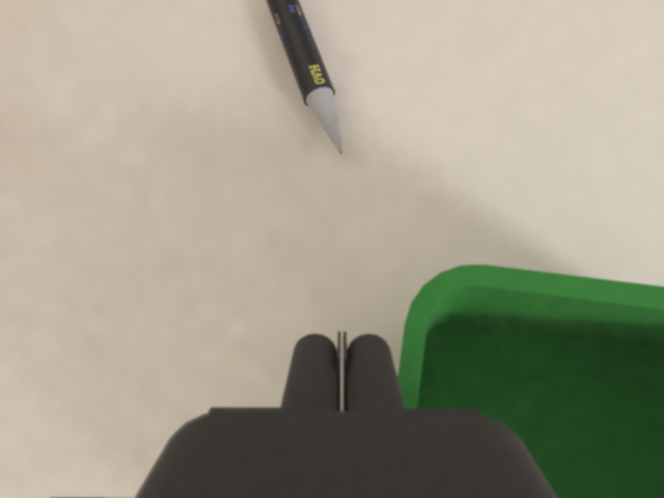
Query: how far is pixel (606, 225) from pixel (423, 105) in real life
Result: roughly 9.7 cm
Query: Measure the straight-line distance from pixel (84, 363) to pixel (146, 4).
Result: Close to 19.4 cm.
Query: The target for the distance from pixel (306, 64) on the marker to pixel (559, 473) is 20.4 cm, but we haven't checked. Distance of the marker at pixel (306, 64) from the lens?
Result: It's about 24 cm away.
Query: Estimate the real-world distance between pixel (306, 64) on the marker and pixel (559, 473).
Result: approx 20.2 cm
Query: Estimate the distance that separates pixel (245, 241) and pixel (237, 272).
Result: About 1.5 cm apart.
